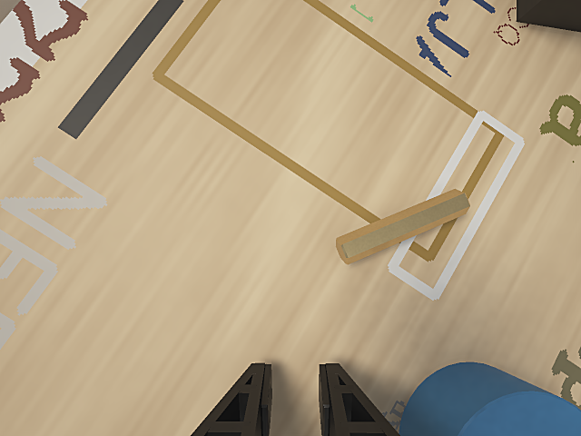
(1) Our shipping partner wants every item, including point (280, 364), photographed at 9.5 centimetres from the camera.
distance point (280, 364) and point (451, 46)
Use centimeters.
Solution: Approximately 13.2 centimetres.
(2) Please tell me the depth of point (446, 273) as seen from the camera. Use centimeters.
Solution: Approximately 13.1 centimetres.
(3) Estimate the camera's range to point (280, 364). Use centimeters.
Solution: Approximately 12.1 centimetres.
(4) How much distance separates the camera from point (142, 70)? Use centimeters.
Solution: Approximately 12.5 centimetres.
